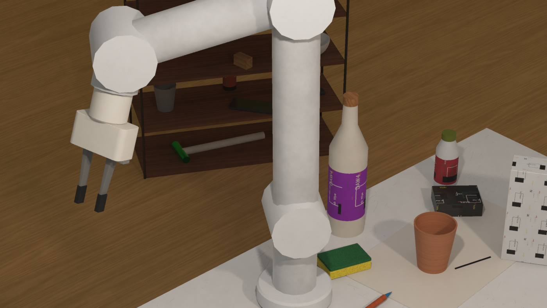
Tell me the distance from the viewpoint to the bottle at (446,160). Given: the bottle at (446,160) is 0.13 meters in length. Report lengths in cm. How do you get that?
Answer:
True size = 13.0 cm (given)
Opposite edges: (444, 185), (449, 129)
Size in the image = sqrt((449 - 444)**2 + (185 - 129)**2) = 56 px
Focal length ~ 1410 px
Depth = focal length * true size / size in the image = 1410 * 13.0 / 56 = 327.3 cm
